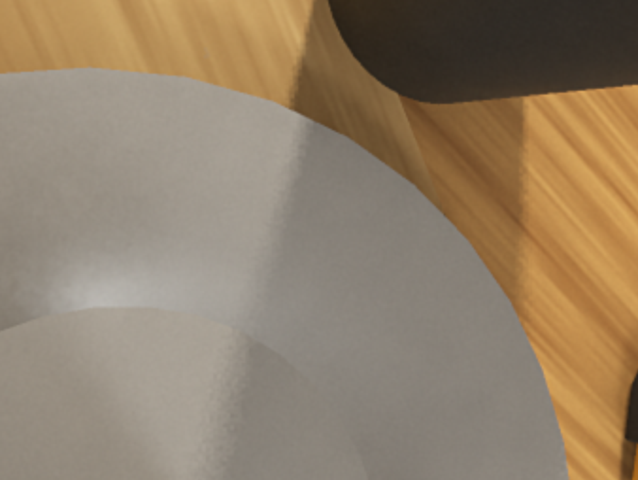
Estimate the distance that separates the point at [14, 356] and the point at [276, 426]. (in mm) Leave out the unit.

50

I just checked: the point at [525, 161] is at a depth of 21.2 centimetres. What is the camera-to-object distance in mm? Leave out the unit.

212

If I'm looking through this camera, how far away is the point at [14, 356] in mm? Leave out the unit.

161

